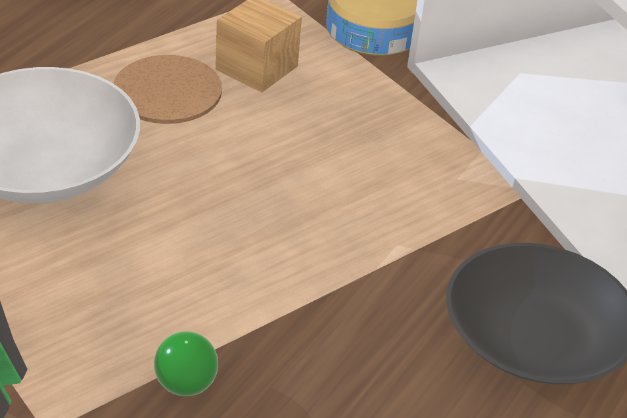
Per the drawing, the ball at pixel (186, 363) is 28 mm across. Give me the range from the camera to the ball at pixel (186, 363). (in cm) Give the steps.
True size = 2.8 cm (your figure)
Edges: (154, 363), (217, 363)
Size in pixels = 217 - 154 = 63 px
Focal length ≈ 1210 px
Distance = focal length * true size / size in pixels = 1210 * 2.8 / 63 = 53.8 cm
